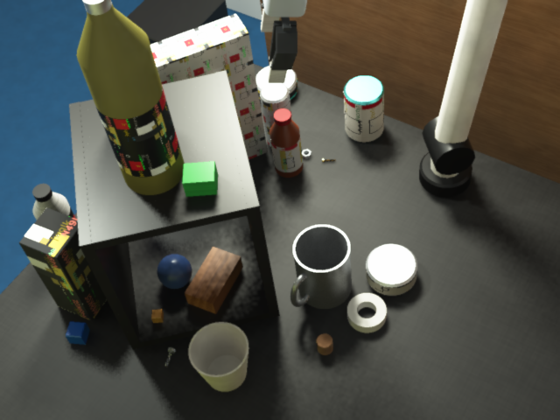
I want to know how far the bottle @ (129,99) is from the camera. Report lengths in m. 0.992 m
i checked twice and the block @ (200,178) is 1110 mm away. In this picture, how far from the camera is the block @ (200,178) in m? 1.11 m
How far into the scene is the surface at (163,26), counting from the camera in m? 2.804 m
